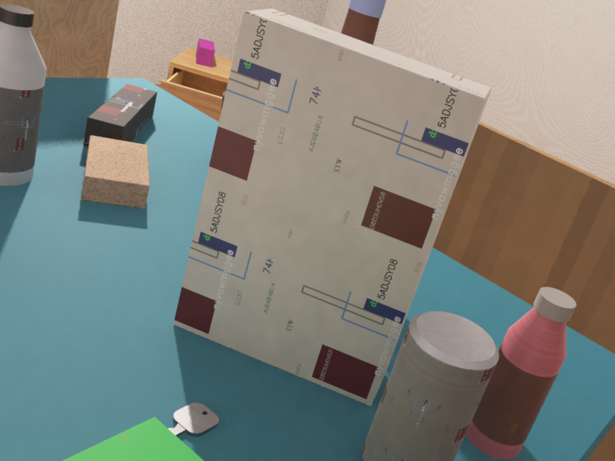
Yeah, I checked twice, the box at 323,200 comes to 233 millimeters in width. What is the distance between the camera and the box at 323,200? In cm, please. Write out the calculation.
True size ≈ 23.3 cm (as stated)
Opposite edges: (209, 164), (432, 247)
Apparent size = √((432 − 209)² + (247 − 164)²) = 238 px
Focal length ≈ 700 px
Depth = focal length × true size / apparent size = 700 × 23.3 / 238 = 68.5 cm
